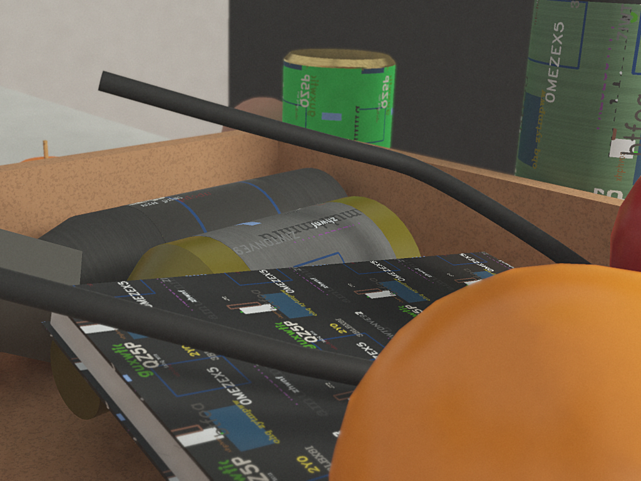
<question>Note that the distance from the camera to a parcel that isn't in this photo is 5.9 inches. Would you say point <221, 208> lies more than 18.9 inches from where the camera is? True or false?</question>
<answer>false</answer>
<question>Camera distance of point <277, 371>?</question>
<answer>about 8.4 inches</answer>
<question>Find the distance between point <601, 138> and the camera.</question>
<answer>about 14.1 inches</answer>
